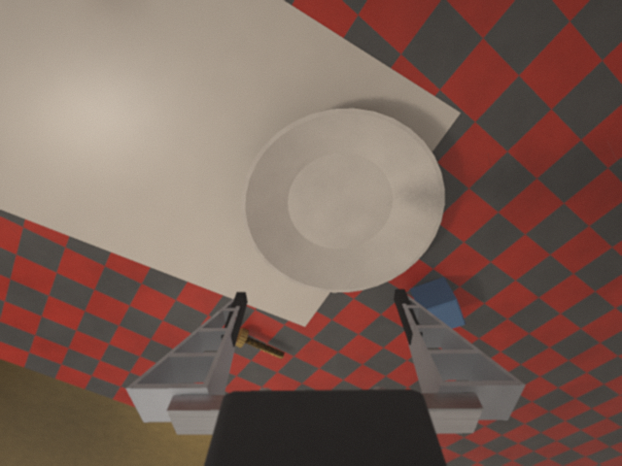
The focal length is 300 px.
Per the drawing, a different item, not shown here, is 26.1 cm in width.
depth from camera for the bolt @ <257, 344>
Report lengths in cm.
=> about 31.9 centimetres
